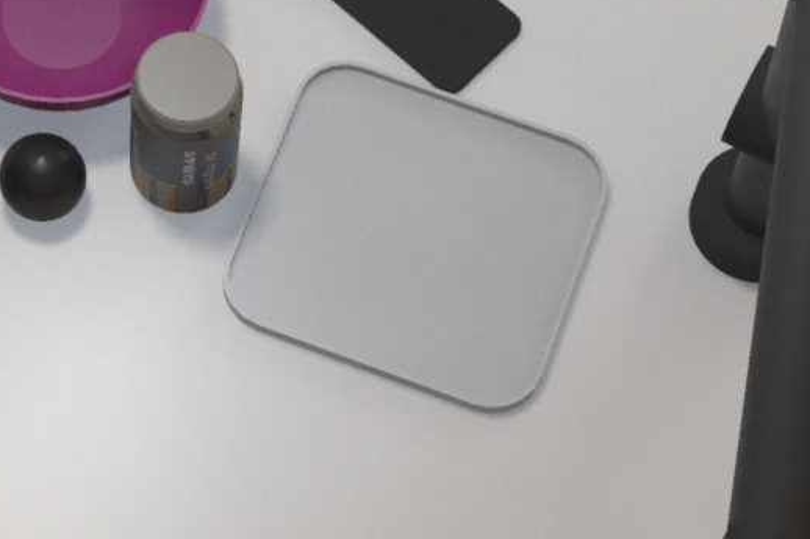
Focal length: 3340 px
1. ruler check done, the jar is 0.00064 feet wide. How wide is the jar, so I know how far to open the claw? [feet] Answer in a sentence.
I think there's been a mix-up: it looks like 0.2 feet, not 0.00064 feet.
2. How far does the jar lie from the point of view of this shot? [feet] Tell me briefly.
Looks like 6.7 feet.
